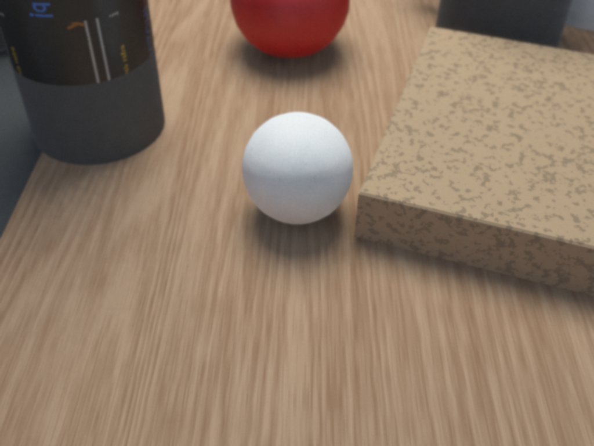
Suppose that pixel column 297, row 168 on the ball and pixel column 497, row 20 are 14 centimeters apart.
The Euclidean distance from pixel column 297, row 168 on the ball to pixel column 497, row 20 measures 14 centimeters.
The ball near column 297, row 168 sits 20 centimeters from the camera.
